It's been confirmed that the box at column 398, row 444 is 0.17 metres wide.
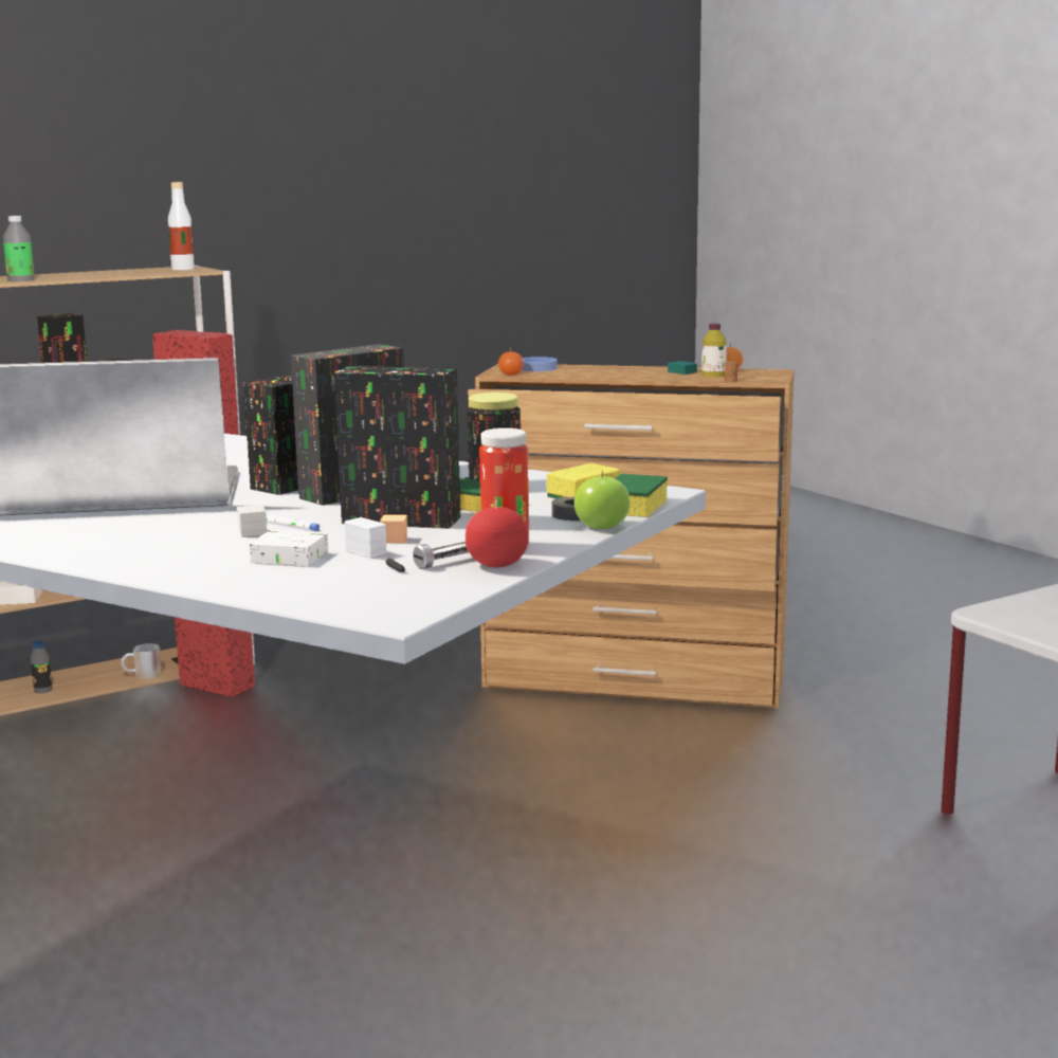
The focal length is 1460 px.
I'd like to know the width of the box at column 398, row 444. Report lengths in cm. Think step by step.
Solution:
Real size ≈ 17.0 cm (from the question)
So the width is 17.0 cm.
